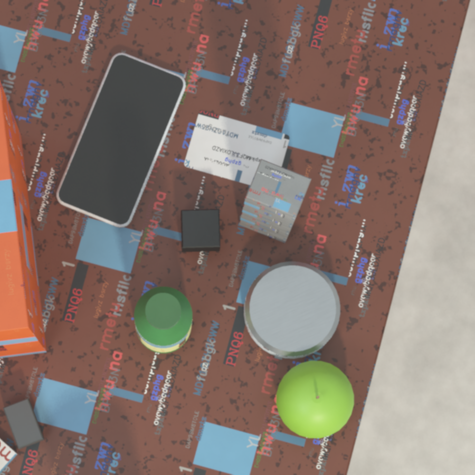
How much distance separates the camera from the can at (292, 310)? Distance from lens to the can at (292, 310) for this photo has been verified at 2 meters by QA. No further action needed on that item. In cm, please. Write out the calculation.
Distance ≈ 200.0 cm (your figure)
There's nothing to calculate: the depth is 200.0 cm.
